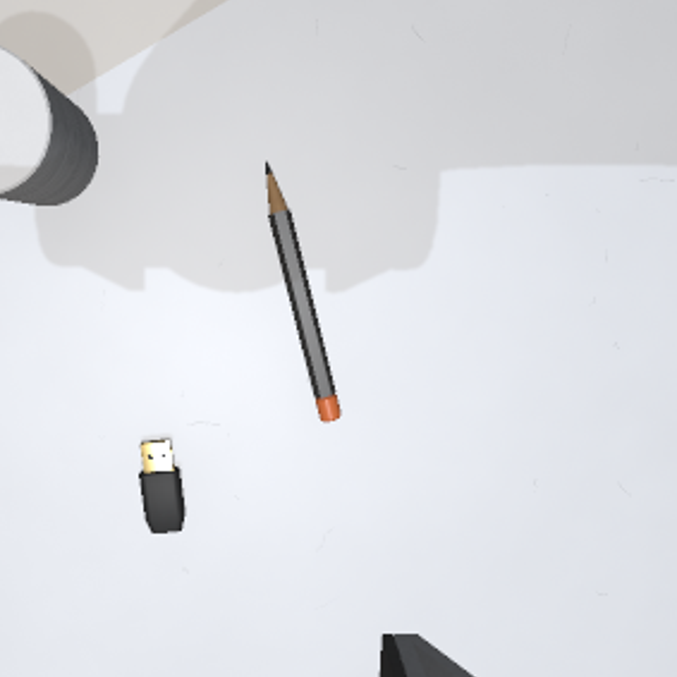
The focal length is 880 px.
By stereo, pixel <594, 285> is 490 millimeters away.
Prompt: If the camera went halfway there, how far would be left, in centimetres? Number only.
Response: 24.5

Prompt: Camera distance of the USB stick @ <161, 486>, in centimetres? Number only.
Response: 46.1

